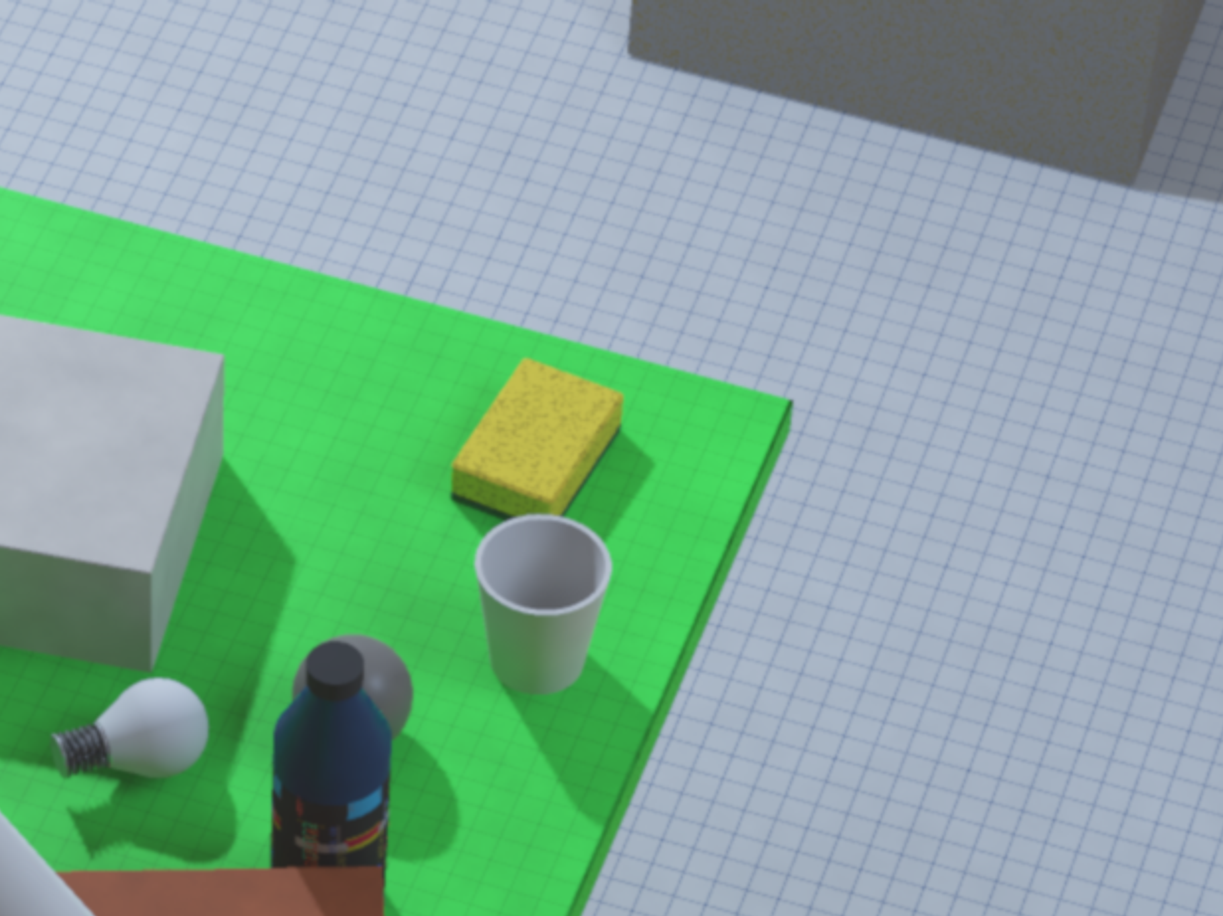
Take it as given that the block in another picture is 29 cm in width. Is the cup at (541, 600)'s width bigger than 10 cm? Nope.
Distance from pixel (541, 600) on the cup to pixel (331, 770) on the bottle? Taking depth into account, pixel (331, 770) on the bottle and pixel (541, 600) on the cup are 28 cm apart.
